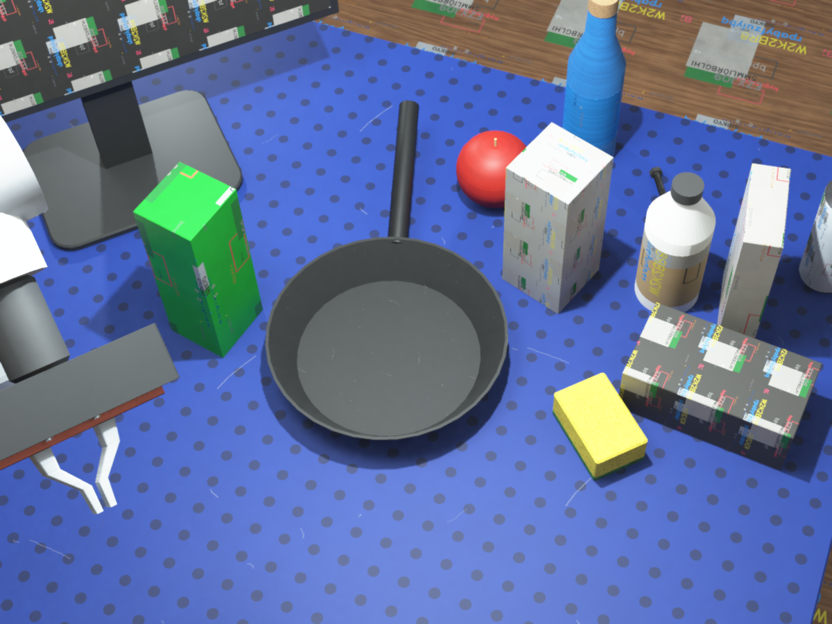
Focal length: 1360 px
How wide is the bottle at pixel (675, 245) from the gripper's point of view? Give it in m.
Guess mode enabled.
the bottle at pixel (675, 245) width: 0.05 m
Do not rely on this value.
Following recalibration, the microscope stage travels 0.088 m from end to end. 0.07 m
